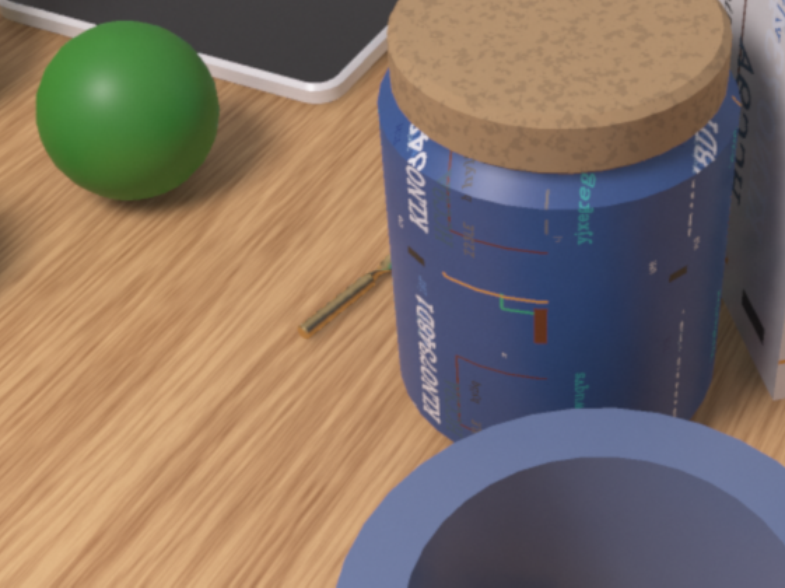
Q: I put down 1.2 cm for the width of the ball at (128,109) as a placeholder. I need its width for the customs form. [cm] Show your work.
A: Depth ~ 42.1 cm
Edge pixels: (35, 110), (218, 110)
Size in pixels = 218 - 35 = 183 px
Focal length ~ 1460 px
Real size = depth * size in pixels / focal length = 42.1 * 183 / 1460 = 5.3 cm
